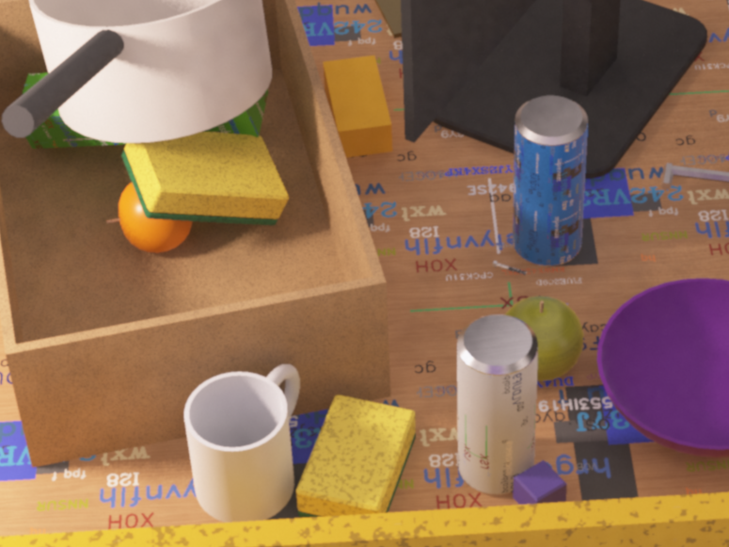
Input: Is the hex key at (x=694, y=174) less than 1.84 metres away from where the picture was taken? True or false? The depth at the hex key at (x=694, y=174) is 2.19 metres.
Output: False.
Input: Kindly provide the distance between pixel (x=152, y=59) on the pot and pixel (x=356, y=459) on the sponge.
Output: 0.42 metres.
